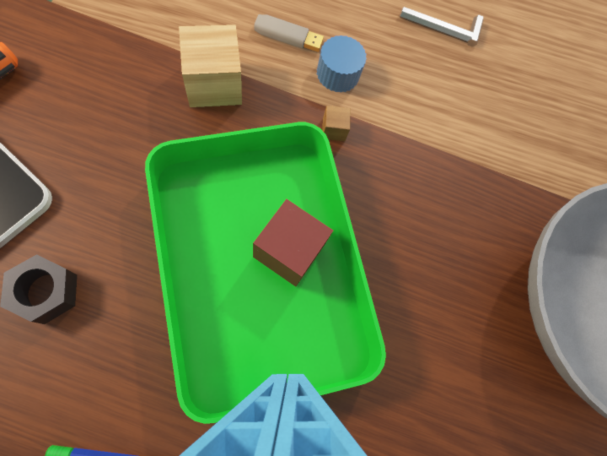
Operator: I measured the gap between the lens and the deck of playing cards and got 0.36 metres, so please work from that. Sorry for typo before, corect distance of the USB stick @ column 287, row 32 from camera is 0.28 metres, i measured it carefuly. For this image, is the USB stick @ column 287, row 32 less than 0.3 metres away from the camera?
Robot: Yes.
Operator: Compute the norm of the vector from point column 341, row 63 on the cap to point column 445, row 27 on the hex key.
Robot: 0.09 metres.
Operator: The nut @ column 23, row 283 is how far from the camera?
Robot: 0.22 metres.
